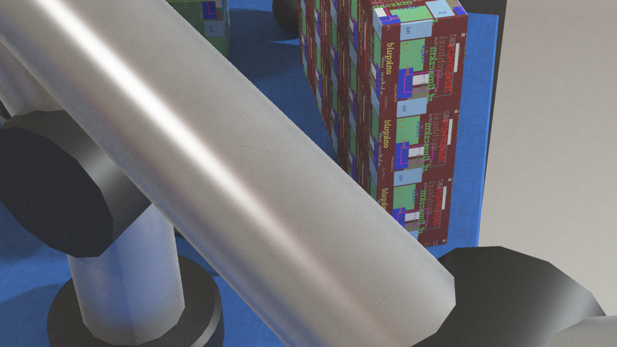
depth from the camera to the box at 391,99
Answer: The camera sees the box at 391,99 at a depth of 637 millimetres.
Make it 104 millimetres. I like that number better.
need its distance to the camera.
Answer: Along the camera's viewing axis, the box at 391,99 is 637 millimetres out.
